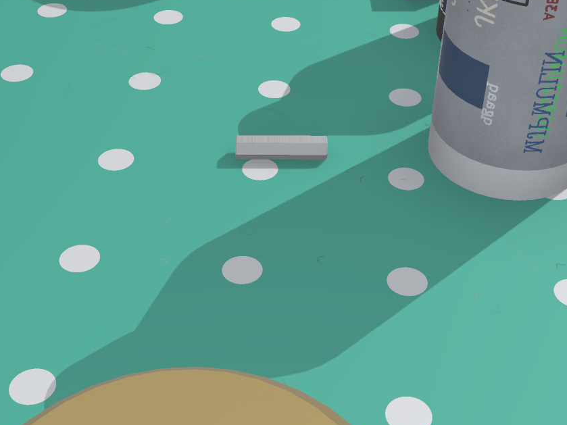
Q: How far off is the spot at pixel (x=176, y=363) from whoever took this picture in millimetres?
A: About 314 millimetres
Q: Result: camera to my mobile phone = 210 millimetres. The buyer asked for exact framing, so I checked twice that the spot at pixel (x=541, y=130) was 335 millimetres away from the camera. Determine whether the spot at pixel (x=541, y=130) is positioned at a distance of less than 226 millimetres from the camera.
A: Nope
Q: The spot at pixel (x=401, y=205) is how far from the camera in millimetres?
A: About 353 millimetres
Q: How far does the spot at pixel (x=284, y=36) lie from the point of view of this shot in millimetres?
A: About 444 millimetres
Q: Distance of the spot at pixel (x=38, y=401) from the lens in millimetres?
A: About 283 millimetres
